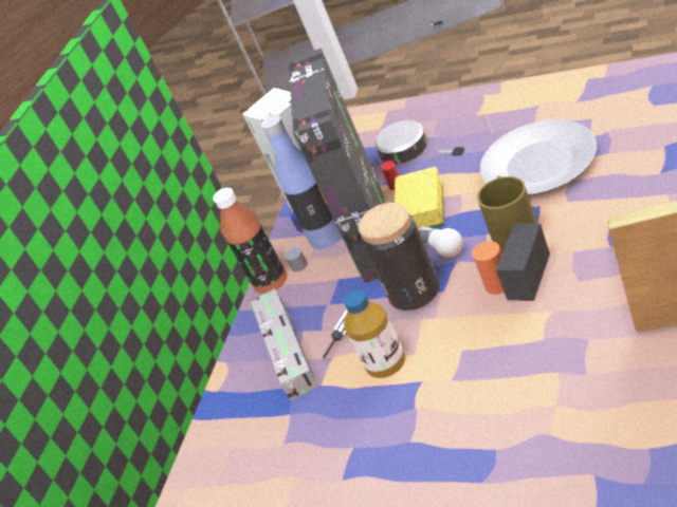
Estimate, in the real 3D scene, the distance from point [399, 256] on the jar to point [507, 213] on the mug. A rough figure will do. About 16 centimetres
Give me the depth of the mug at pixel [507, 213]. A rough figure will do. About 141 centimetres
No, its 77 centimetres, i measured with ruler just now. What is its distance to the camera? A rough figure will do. 77 centimetres
